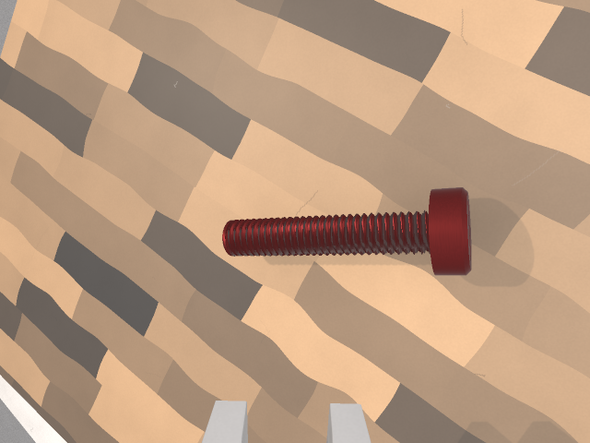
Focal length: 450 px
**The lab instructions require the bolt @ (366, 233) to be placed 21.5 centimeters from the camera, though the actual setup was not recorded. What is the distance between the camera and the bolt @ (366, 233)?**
~16.2 centimeters

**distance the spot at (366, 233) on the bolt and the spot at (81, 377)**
~19.2 centimeters

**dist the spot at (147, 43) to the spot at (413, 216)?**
~15.5 centimeters

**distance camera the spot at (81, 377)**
~25.5 centimeters

